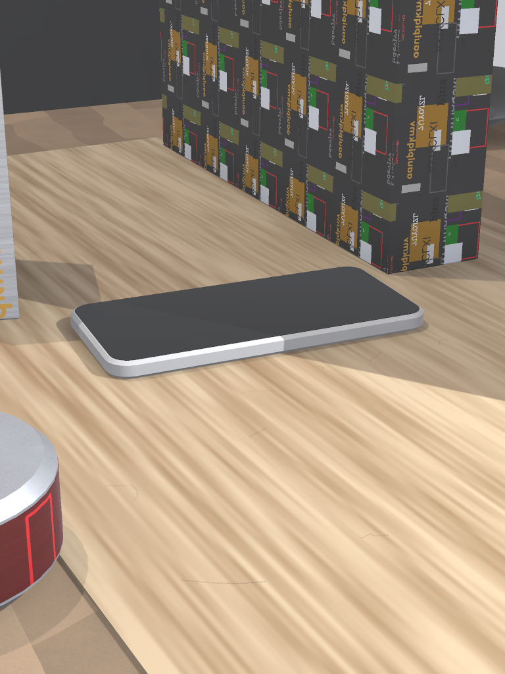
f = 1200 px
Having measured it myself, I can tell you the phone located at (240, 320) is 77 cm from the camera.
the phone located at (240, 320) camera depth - 77 cm.
